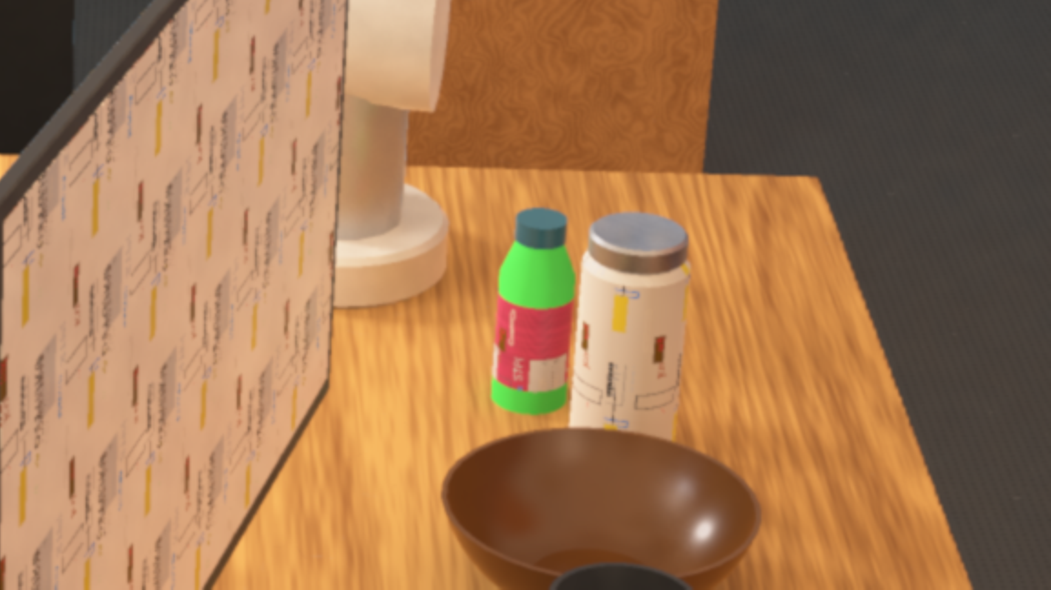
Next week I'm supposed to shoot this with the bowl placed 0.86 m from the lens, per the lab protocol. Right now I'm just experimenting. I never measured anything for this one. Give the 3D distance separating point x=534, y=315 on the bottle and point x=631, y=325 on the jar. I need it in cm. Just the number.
11

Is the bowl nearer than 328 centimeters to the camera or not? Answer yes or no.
Yes

